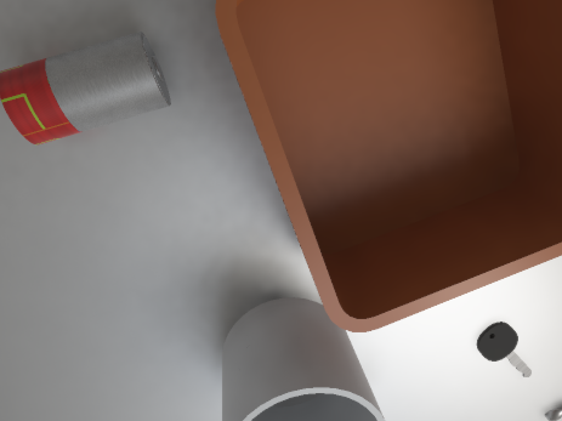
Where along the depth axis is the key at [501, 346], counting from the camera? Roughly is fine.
13 inches, roughly.
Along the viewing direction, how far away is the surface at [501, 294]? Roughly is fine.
Maybe 12 inches.
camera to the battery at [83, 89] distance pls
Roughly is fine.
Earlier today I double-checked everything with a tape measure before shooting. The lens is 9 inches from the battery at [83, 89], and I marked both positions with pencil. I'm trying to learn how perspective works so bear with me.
According to the information above, 9 inches.
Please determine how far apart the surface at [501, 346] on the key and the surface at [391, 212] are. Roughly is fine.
5 inches
